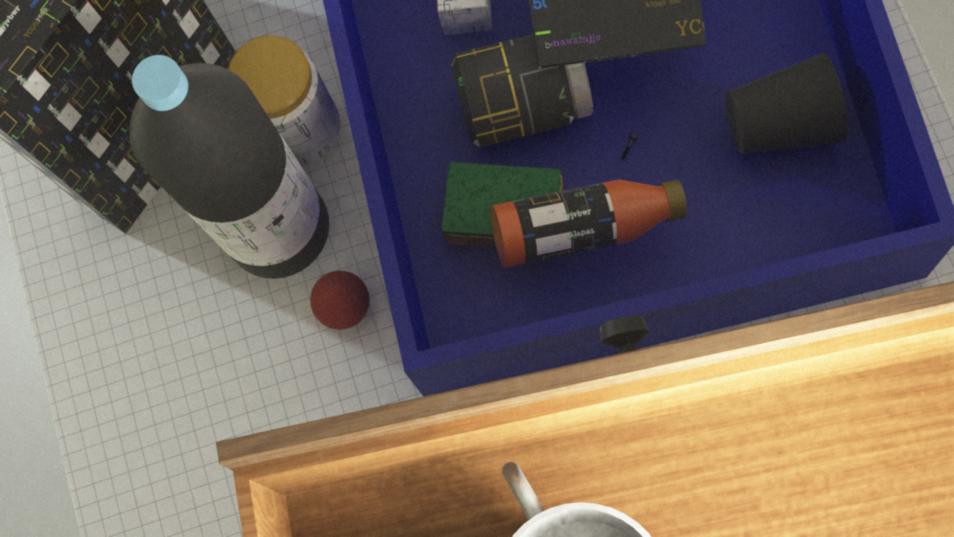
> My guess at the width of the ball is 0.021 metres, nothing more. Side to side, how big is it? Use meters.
0.045 metres
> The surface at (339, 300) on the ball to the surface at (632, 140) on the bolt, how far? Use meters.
0.269 metres
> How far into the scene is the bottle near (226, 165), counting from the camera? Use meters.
0.905 metres
